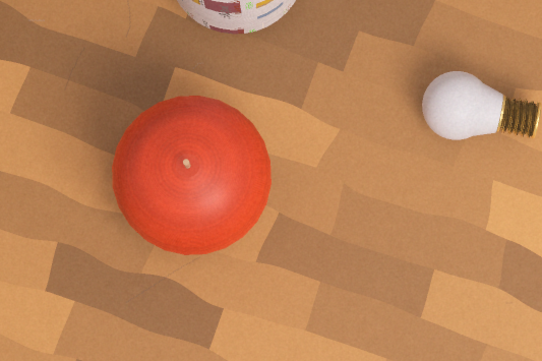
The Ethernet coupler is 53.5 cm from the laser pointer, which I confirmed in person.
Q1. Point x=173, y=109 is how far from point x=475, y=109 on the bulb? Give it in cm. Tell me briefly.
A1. Somewhere around 13 centimeters.

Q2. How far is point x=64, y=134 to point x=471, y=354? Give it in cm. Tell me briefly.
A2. Around 20.3 centimeters, point to point.

